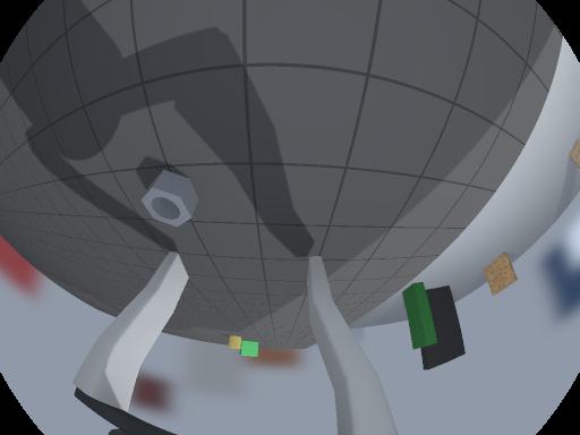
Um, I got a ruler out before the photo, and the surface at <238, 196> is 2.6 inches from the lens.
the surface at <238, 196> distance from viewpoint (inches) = 2.6
